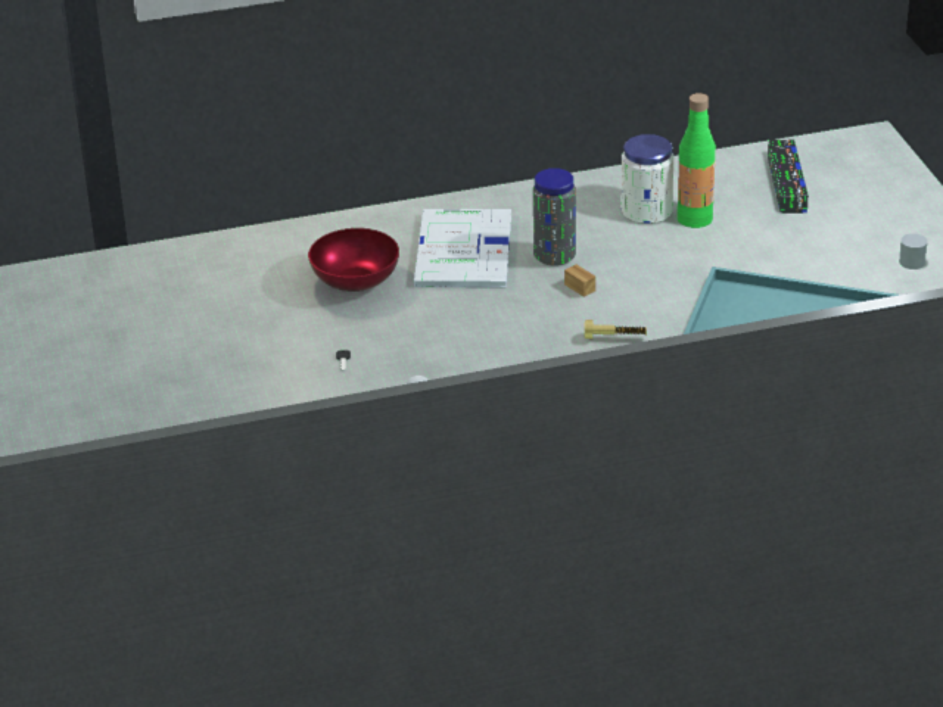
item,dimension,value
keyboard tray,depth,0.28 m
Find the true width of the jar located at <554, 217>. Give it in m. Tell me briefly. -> Somewhere near 0.07 m.
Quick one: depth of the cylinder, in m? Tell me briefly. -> Maybe 3.82 m.
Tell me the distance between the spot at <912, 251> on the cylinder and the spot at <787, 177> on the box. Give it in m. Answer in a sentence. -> The distance is about 0.29 m.
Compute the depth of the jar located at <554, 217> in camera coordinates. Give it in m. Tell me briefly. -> About 3.81 m from the camera.
